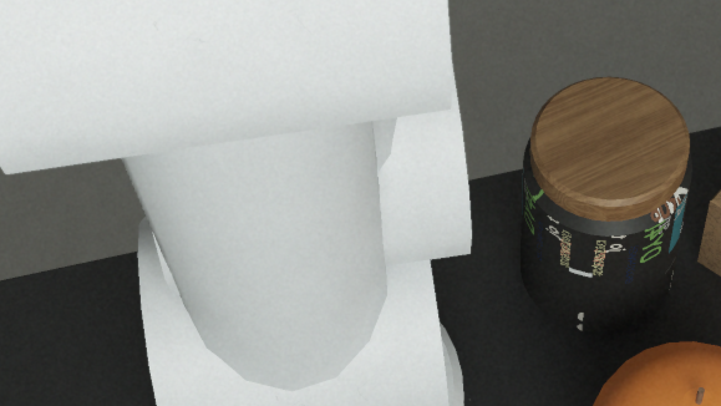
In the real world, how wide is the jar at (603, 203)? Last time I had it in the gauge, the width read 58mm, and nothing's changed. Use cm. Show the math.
Actual size ≈ 5.8 cm (your figure)
No estimate is needed, so the answer is 5.8 cm.
